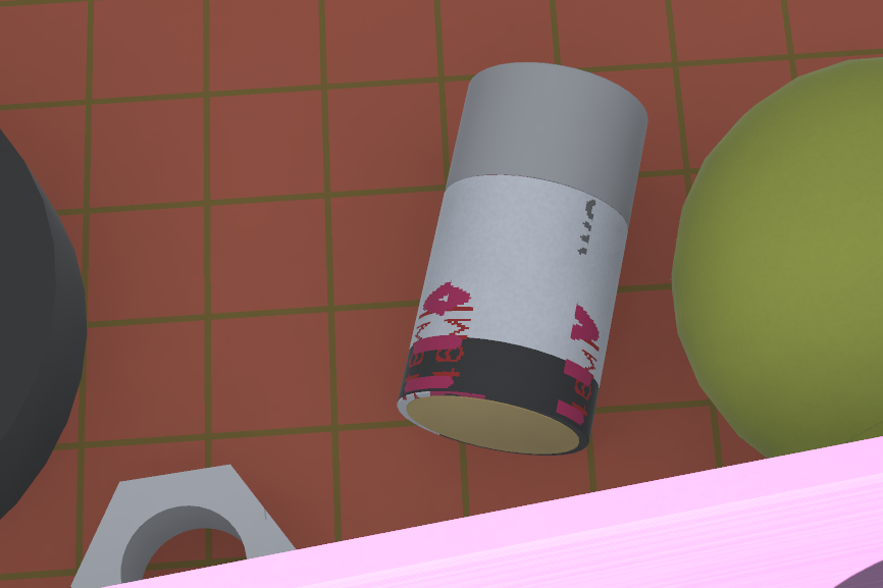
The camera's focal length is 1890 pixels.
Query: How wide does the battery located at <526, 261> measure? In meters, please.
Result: 0.032 m
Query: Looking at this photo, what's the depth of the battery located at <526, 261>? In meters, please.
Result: 0.311 m
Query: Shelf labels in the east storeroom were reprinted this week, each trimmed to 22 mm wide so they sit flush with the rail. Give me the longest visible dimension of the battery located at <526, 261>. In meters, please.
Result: 0.067 m
